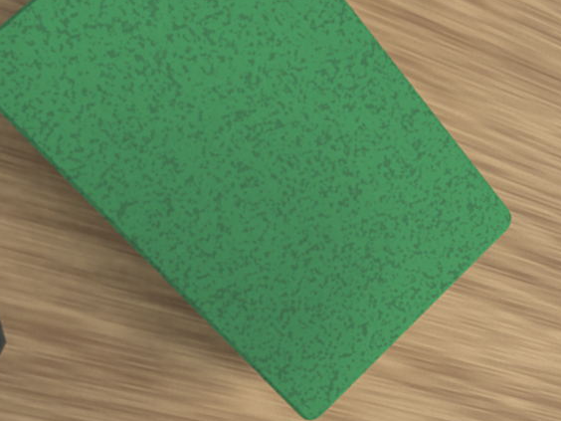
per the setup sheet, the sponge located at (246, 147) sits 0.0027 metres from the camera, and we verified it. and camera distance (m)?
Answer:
I think there's been a mix-up: it looks like 0.124 metres, not 0.0027 metres.
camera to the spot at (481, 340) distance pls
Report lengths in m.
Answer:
0.184 metres
